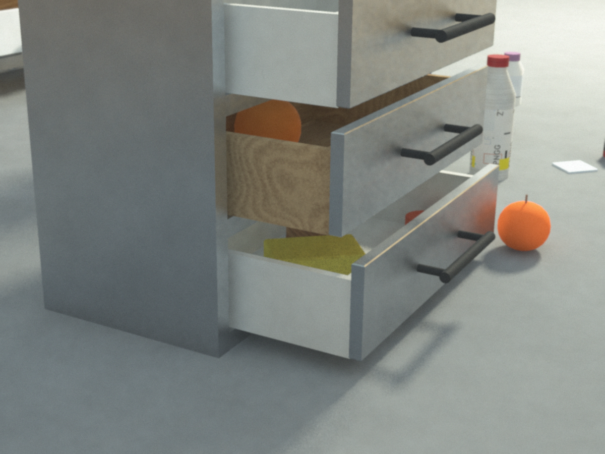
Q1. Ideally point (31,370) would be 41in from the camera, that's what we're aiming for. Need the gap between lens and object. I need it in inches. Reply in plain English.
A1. The distance between the lens and point (31,370) is 33.4in.

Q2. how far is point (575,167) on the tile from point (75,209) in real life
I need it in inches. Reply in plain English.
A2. The Euclidean distance from point (575,167) on the tile to point (75,209) measures 32in.

